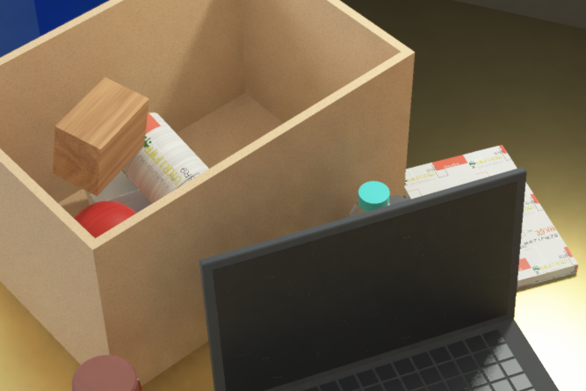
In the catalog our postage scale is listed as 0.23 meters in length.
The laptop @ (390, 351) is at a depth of 1.37 meters.
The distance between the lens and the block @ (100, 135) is 1.33 meters.
